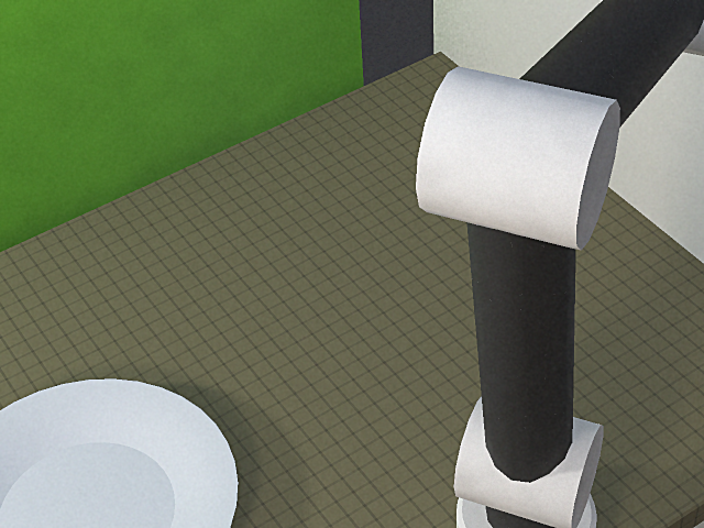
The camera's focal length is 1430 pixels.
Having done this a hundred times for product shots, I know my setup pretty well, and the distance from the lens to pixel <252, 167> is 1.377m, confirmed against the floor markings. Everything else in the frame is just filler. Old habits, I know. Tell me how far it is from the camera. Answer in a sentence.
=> The camera sees pixel <252, 167> at a depth of 1.377m.
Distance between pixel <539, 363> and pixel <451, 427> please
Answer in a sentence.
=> As the crow flies, pixel <539, 363> to pixel <451, 427> is 0.311m.
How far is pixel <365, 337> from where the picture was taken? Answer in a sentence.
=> Measured from the camera, pixel <365, 337> is 1.214m away.
